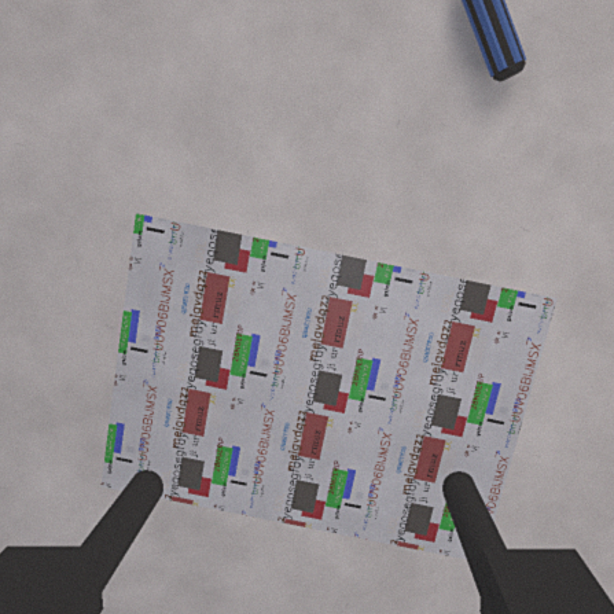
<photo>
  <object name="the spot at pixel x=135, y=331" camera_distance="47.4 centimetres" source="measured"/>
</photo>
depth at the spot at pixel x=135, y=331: 47.4 centimetres
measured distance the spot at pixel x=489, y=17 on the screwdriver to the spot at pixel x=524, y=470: 39.3 centimetres
